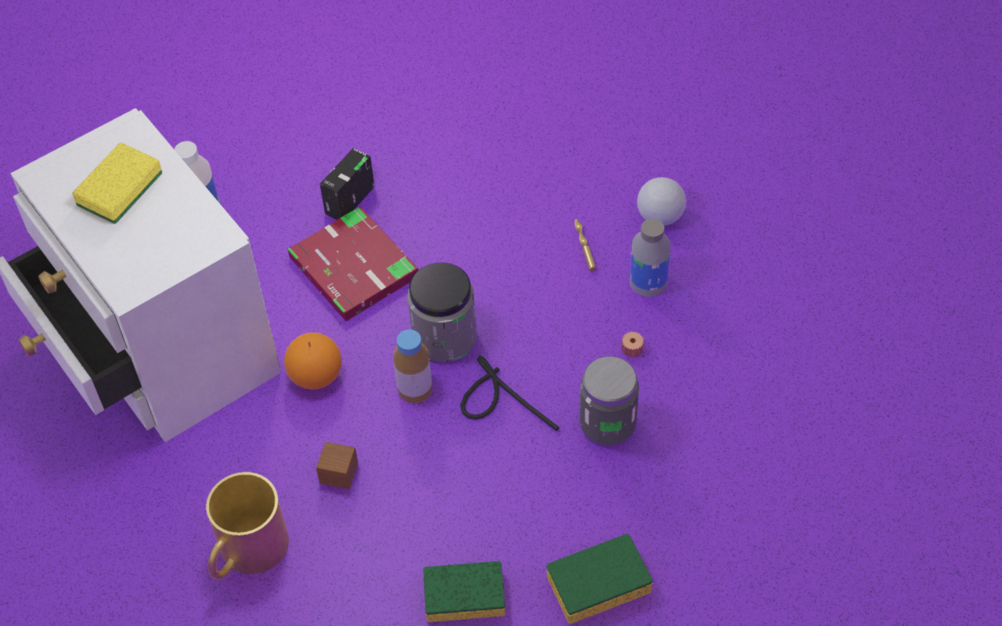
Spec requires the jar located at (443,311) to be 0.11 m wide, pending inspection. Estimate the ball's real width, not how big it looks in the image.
0.07 m
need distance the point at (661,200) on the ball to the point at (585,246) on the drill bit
0.12 m
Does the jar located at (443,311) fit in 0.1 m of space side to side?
Yes
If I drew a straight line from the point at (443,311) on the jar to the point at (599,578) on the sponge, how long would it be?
0.39 m
